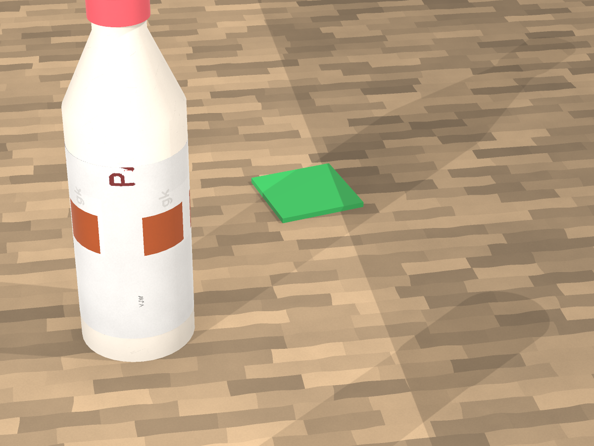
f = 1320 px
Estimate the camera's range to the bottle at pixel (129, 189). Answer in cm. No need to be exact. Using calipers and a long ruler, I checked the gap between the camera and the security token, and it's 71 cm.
63 cm
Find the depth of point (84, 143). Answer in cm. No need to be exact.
63 cm
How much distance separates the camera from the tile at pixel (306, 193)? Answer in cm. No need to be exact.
83 cm
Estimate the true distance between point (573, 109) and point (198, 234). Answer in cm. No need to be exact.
31 cm
